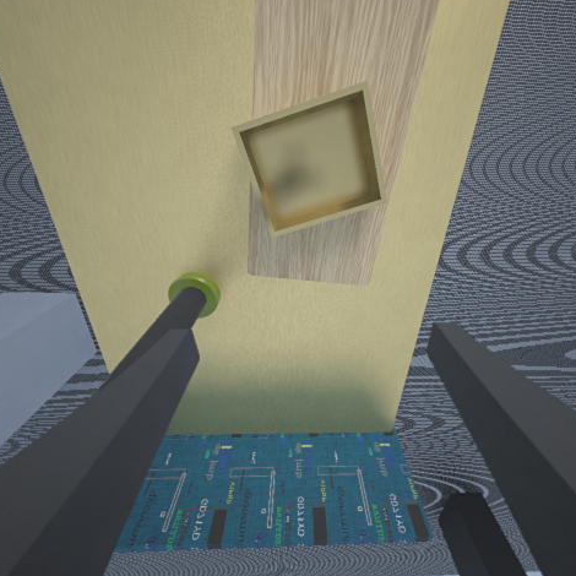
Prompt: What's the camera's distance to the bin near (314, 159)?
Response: It's roughly 37.6cm from the lens.

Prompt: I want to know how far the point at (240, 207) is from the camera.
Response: The depth is 41.9cm.

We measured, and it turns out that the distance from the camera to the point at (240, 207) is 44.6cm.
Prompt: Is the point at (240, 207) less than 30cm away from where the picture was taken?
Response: no

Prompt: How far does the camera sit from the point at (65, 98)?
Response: 38cm from the camera.

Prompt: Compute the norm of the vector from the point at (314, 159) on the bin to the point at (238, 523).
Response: It comes to 73.5cm.

